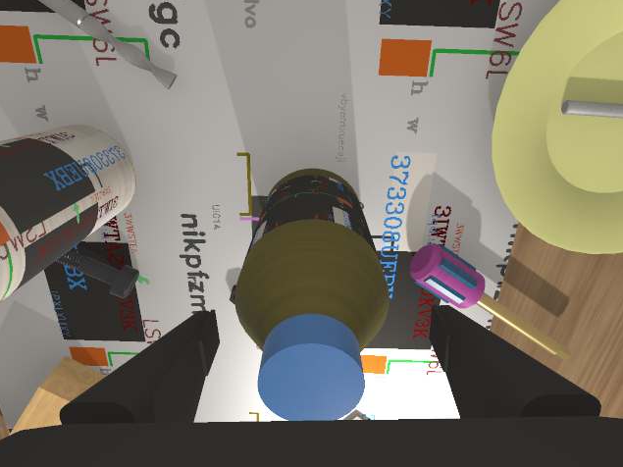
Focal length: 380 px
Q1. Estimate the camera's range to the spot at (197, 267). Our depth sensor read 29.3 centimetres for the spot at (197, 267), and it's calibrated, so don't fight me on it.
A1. No need to estimate: it's 29.3 centimetres.

